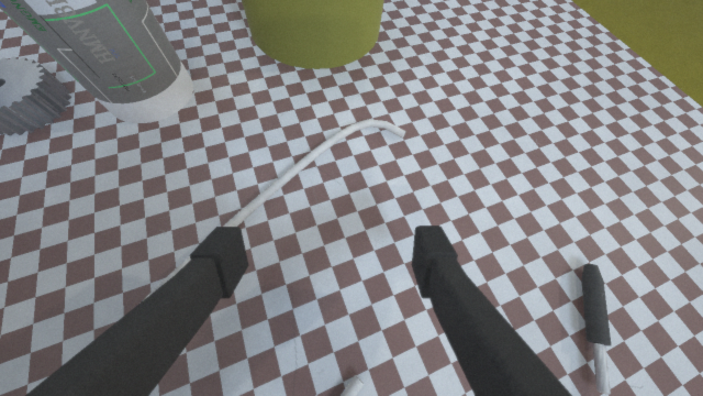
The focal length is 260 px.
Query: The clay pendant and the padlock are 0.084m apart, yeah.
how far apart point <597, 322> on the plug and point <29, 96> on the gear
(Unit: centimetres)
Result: About 28.8cm
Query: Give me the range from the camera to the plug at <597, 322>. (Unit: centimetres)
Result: About 11.1cm
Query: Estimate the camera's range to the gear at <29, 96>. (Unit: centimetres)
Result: About 13.4cm
